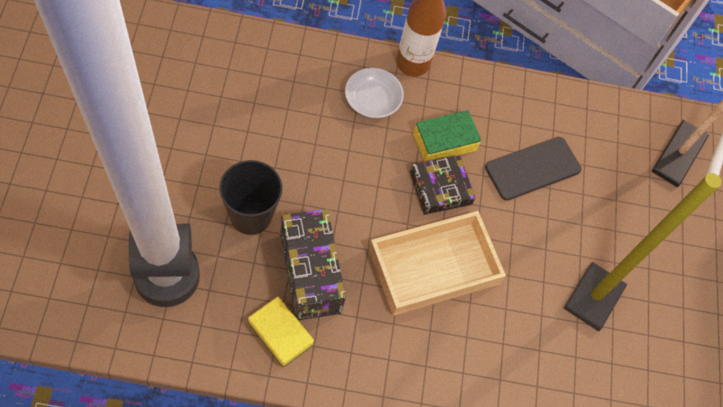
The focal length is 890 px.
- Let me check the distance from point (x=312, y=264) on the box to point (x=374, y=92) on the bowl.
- Approximately 0.37 m.
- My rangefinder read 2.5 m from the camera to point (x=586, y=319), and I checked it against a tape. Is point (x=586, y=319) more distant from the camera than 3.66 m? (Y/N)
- N
